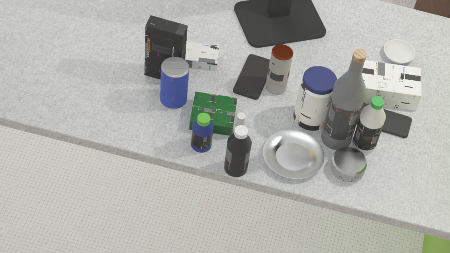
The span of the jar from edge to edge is 0.08 meters.
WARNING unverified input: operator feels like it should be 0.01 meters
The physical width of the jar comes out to 0.08 meters.
